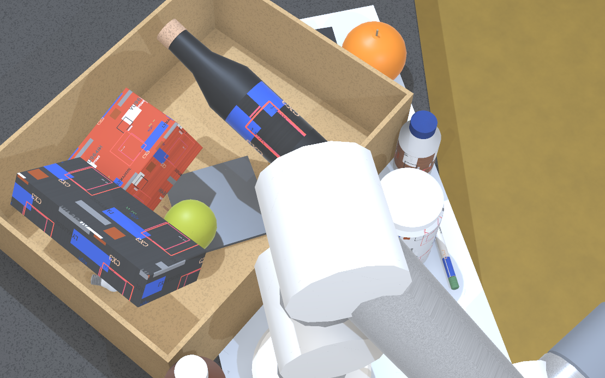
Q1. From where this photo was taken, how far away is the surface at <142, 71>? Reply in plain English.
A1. Measured from the camera, the surface at <142, 71> is 44.9 inches away.

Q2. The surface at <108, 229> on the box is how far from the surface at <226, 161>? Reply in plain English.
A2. The distance from the surface at <108, 229> on the box to the surface at <226, 161> is 10 inches.

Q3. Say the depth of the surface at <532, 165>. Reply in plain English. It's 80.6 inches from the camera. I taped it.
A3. The surface at <532, 165> has a depth from the camera of 80.6 inches.

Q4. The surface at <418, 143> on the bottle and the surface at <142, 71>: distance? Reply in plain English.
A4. Measured in 3D, the distance from the surface at <418, 143> on the bottle to the surface at <142, 71> is 13.7 inches.

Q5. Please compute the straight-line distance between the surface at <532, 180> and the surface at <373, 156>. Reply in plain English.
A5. A straight line from the surface at <532, 180> to the surface at <373, 156> would be 40.9 inches long.

